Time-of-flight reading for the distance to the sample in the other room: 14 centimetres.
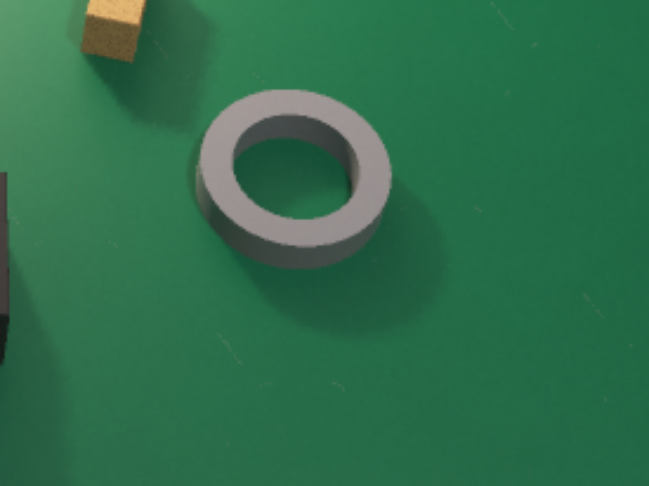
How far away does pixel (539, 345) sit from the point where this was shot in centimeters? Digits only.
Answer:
177
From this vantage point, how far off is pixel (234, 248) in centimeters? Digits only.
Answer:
177
